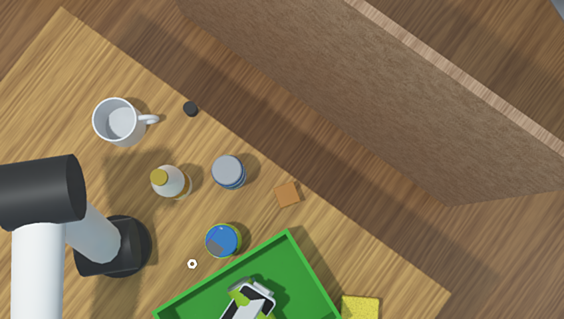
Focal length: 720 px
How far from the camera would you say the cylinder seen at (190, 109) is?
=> Around 148 centimeters
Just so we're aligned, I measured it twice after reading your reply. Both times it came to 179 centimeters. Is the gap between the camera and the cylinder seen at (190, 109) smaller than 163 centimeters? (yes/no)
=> No
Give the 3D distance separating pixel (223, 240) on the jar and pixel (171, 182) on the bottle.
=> Around 19 centimeters
